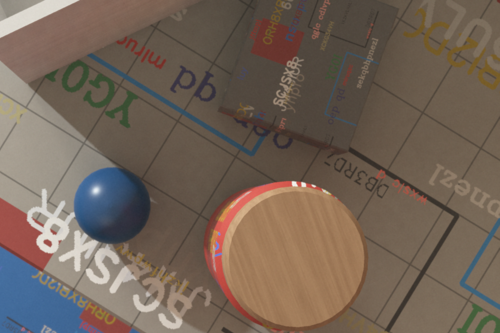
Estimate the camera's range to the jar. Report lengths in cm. 36.9 centimetres
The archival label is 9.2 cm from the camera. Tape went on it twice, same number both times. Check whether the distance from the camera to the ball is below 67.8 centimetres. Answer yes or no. yes
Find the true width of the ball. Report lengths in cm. 3.9 centimetres
